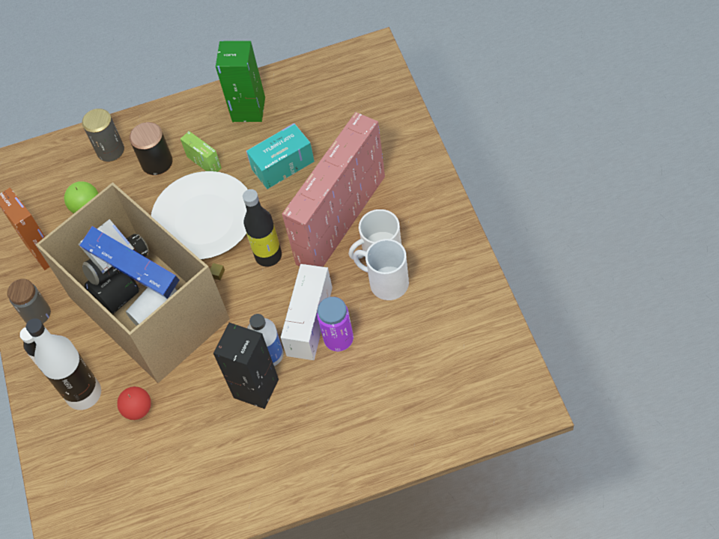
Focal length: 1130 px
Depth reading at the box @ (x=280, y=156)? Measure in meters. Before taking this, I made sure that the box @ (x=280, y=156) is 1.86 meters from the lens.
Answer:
That's given as 1.86 meters.
